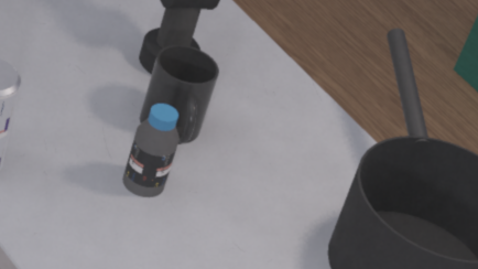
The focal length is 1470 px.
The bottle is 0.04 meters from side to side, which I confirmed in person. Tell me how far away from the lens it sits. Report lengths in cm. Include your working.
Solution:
Physical span = 4.0 cm (your figure)
Edge pixels: (132, 144), (173, 156)
Span in pixels = sqrt((173 - 132)^2 + (156 - 144)^2) = 43 px
Depth = focal length * physical span / span in pixels = 1470 * 4.0 / 43 = 136.7 cm
